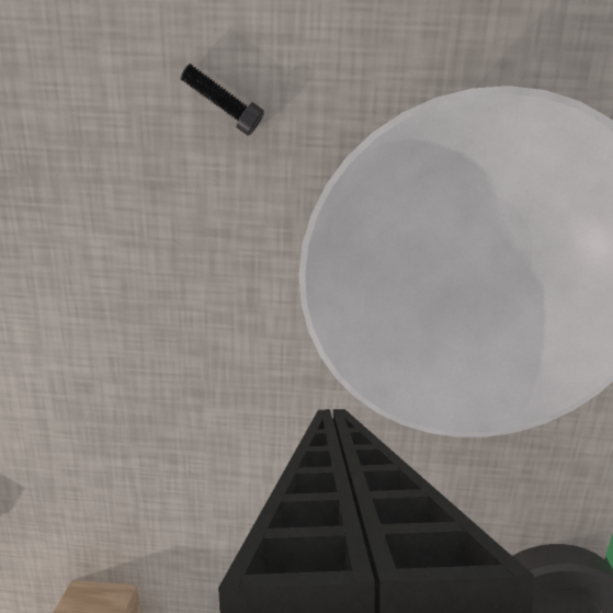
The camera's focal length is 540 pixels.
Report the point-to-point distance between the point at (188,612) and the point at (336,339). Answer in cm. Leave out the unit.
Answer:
28
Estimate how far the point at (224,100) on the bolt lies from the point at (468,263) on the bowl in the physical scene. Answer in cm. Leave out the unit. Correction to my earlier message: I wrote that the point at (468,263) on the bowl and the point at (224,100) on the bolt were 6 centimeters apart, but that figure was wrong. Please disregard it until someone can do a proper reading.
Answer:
16
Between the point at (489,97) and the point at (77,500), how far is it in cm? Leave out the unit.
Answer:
37
